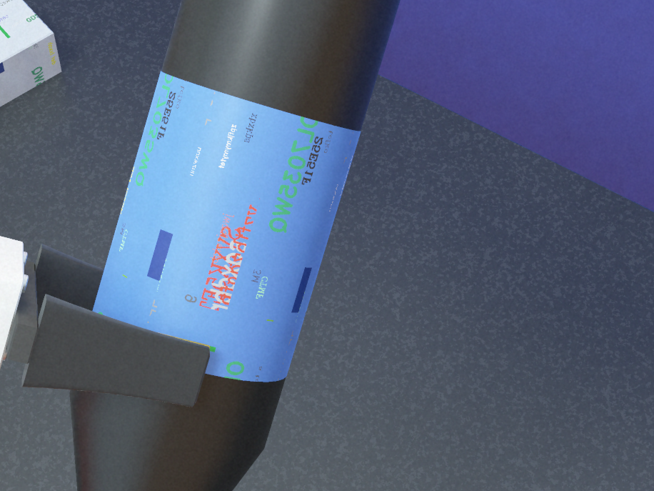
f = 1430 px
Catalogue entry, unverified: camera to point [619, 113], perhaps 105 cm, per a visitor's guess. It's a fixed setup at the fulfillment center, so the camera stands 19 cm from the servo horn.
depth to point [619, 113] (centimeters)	98
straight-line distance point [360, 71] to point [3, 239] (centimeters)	12
